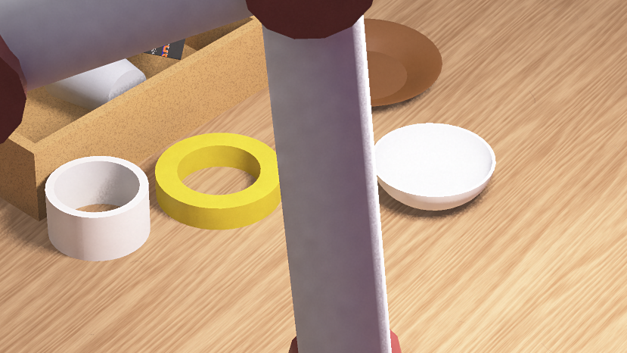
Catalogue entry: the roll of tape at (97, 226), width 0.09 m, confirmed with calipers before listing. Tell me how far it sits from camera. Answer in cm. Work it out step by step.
Actual span: about 9.0 cm (from the question)
Edges: (46, 210), (149, 206)
Apparent span = sqrt((149 - 46)^2 + (210 - 206)^2) = 103 px
Focal length: about 2590 px
Depth = focal length * actual span / apparent span = 2590 * 9.0 / 103 = 226.3 cm
